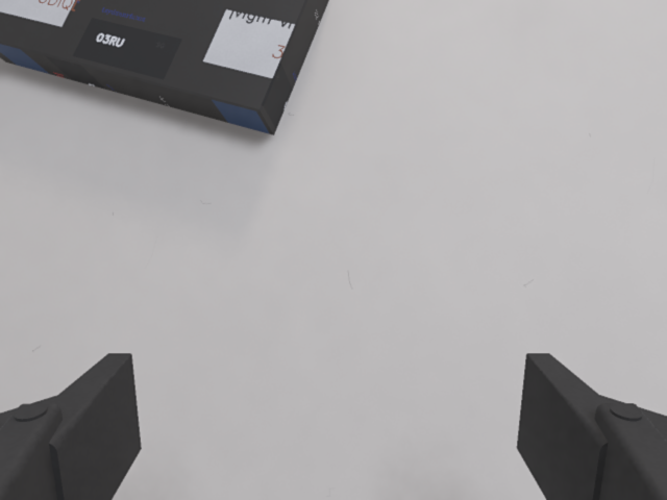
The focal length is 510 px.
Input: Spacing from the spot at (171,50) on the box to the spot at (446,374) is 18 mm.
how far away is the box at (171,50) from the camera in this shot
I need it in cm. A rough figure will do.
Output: ~22 centimeters.
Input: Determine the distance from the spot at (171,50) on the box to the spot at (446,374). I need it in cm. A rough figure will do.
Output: It looks closer to 18 centimeters, so I'd double-check that 18 mm.
